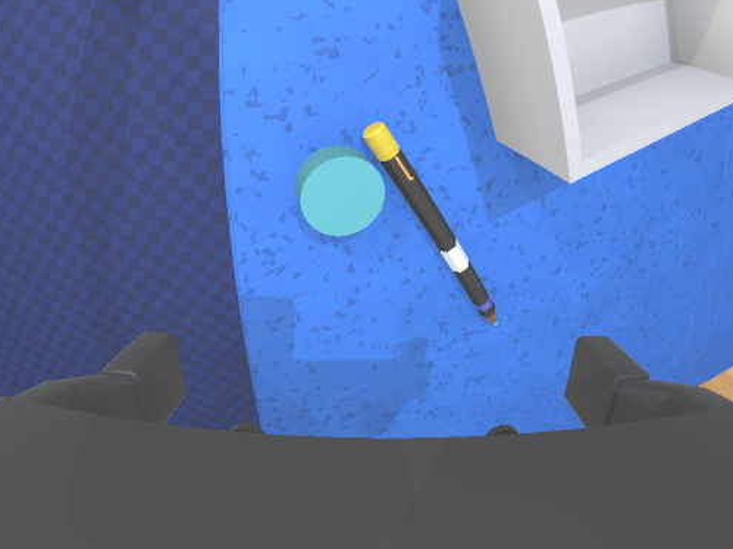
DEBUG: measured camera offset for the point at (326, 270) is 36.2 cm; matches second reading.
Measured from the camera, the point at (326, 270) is 36.2 cm away.
